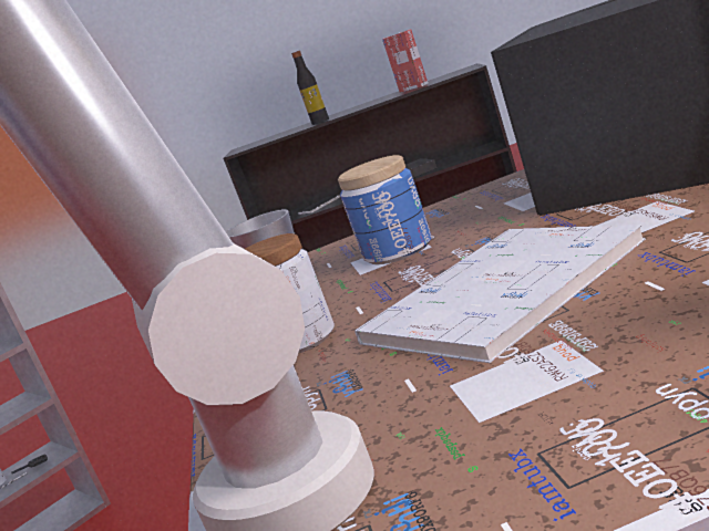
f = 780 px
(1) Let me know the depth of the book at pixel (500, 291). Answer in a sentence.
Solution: The book at pixel (500, 291) sits 67.9 cm from the camera.
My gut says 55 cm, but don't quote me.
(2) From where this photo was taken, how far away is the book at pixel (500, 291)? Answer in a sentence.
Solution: The depth at the book at pixel (500, 291) is 67.9 cm.
